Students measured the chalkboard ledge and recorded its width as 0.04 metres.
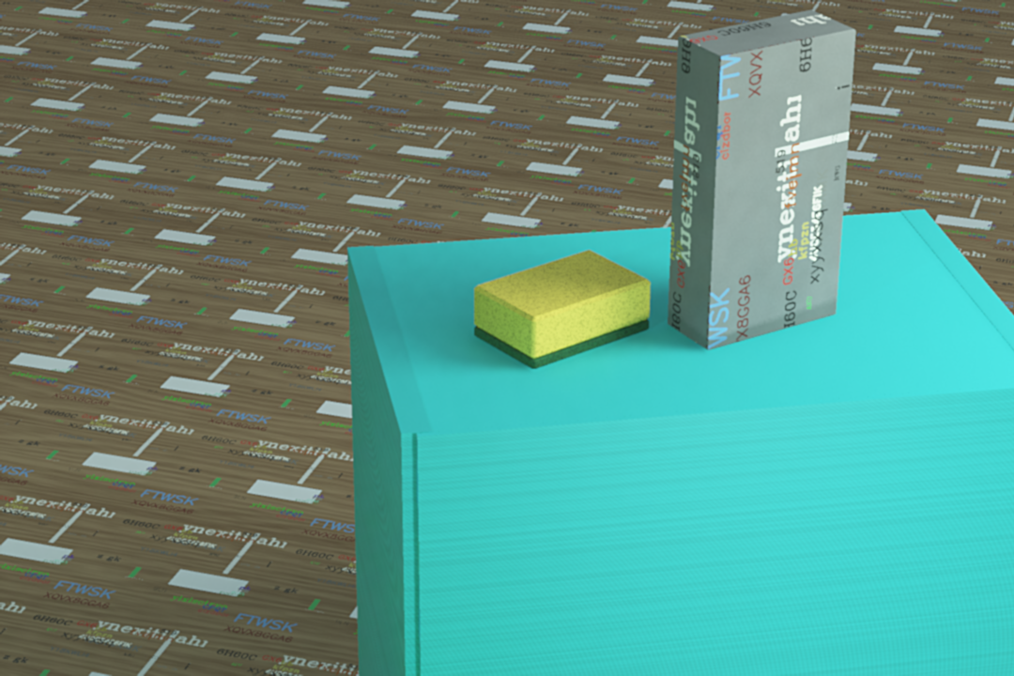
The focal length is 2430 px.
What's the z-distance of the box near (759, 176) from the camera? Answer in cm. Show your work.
True size ≈ 18.1 cm
Opposite edges: (755, 336), (767, 19)
Size in the image = √((767 - 755)² + (336 - 19)²) = 317 px
Depth = focal length · true size / size in the image = 2430 · 18.1 / 317 = 138.7 cm
